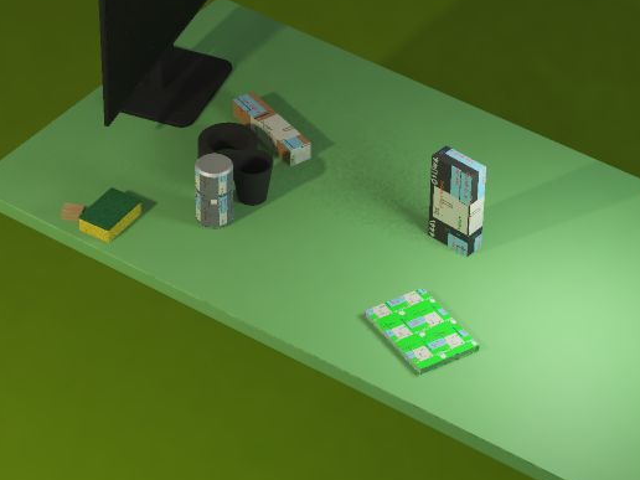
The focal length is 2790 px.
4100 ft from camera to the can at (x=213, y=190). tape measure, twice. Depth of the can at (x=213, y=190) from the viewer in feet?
Roughly 15.9 ft. The 4100 ft figure must have the wrong number or unit.
